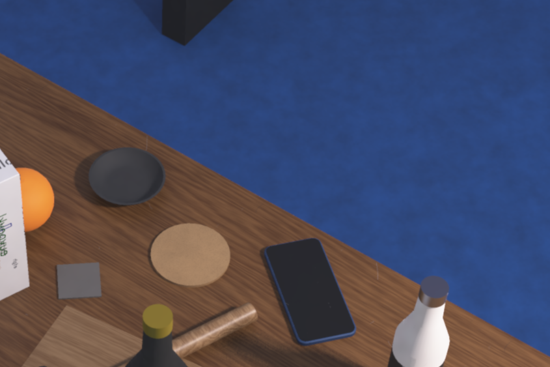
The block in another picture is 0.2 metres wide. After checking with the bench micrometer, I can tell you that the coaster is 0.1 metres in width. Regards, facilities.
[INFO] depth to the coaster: 1.91 metres.
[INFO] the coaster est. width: 0.1 metres.
